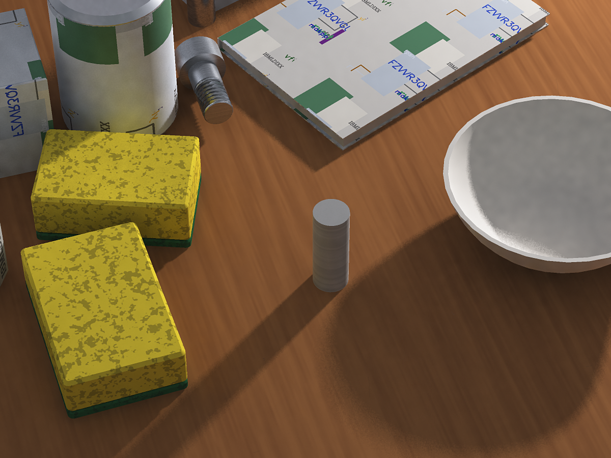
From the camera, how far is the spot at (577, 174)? Its depth is about 116.9 cm.
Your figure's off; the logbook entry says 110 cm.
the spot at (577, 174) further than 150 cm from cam no
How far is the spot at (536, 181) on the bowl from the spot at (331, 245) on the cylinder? I get 14.9 cm.
